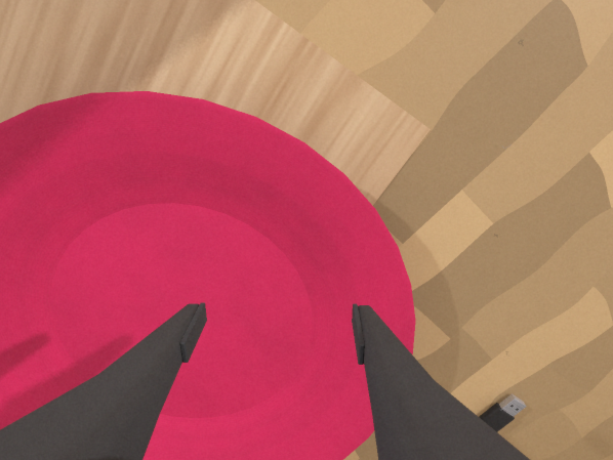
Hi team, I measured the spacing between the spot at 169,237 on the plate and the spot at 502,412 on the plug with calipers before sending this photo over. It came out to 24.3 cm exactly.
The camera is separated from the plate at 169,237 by 20.8 cm.
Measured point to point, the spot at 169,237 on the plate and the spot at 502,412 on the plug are 24.3 cm apart.
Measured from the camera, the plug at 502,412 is 25.6 cm away.
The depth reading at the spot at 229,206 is 19.9 cm.
